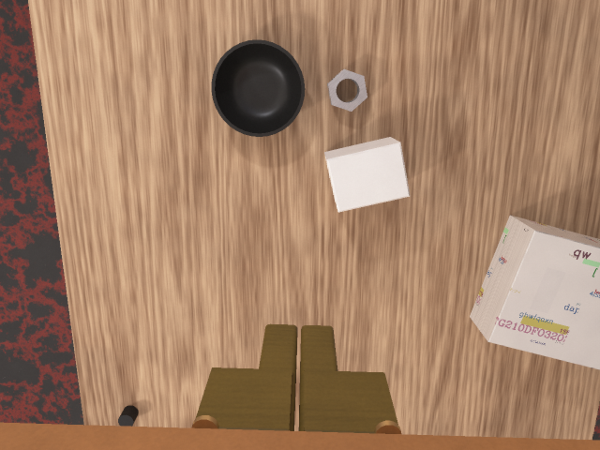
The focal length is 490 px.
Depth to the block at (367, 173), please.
16.3 in
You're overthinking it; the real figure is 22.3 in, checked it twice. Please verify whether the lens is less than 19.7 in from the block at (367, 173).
nope
